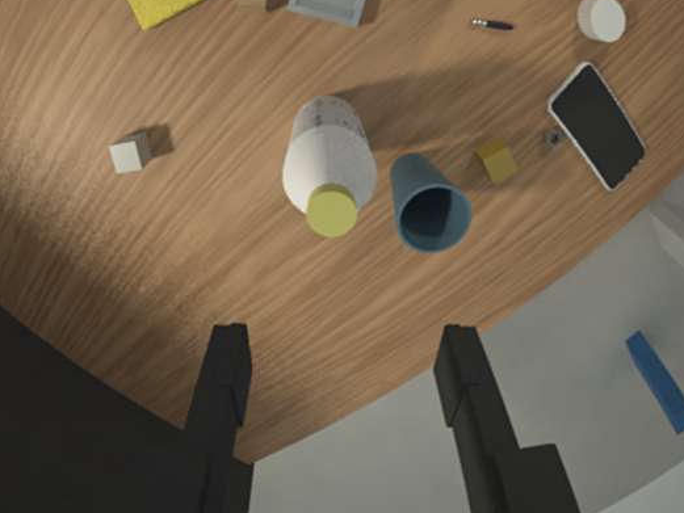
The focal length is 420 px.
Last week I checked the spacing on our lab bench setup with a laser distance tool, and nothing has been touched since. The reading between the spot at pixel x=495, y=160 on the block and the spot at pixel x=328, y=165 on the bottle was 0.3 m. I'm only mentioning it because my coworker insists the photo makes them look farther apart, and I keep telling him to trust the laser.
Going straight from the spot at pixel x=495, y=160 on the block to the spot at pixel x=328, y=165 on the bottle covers 0.3 m.
